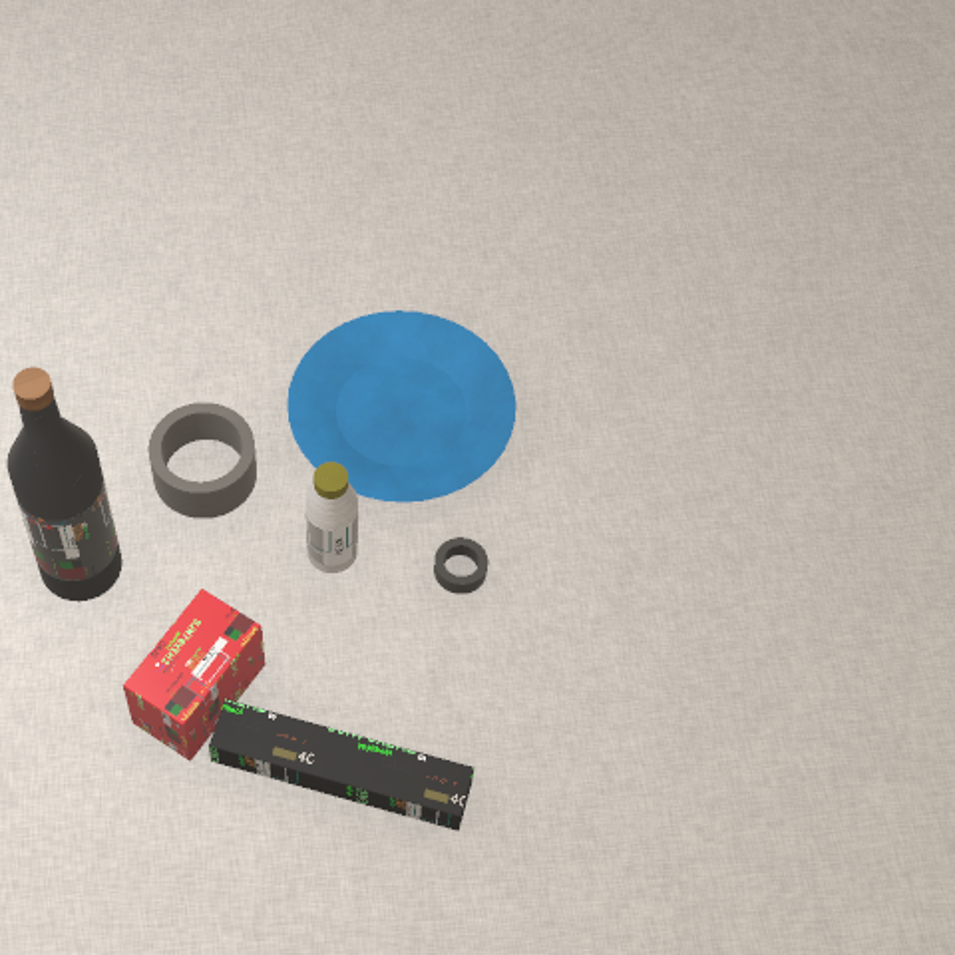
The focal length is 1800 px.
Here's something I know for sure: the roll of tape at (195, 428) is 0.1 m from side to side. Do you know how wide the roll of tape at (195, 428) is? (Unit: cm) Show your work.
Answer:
Physical span = 10.0 cm (as stated)
Answer: 10.0 cm
